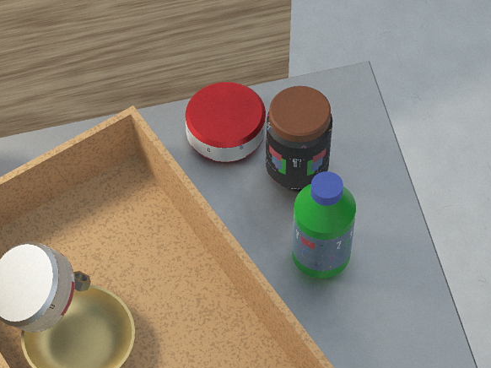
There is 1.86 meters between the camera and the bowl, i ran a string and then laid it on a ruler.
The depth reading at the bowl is 1.86 meters.
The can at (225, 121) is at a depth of 1.96 meters.
